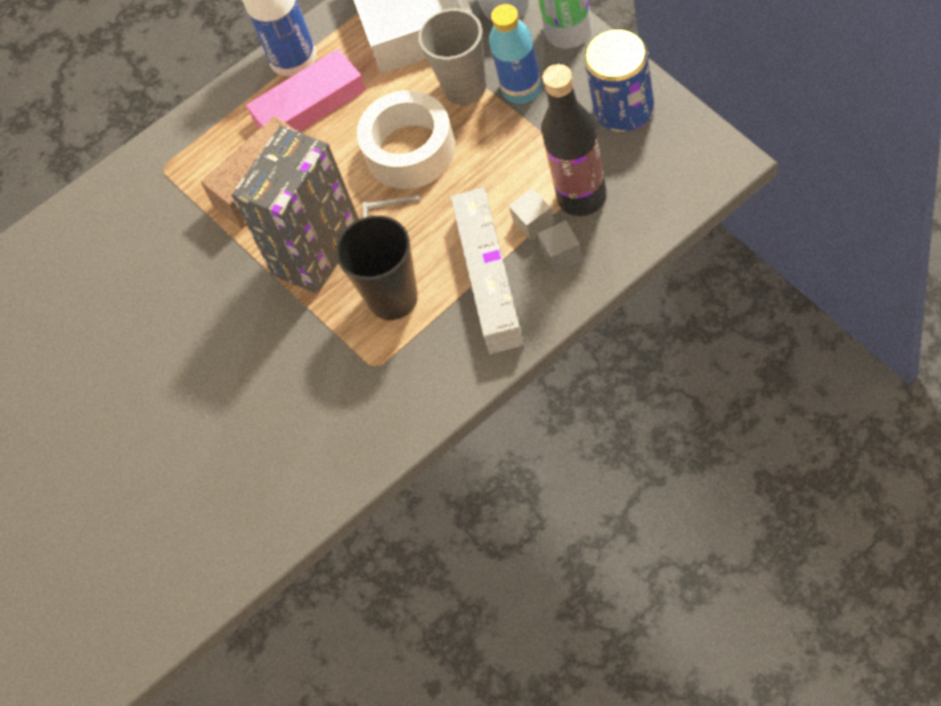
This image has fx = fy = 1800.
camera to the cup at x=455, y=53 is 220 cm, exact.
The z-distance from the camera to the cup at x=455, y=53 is 220 cm.
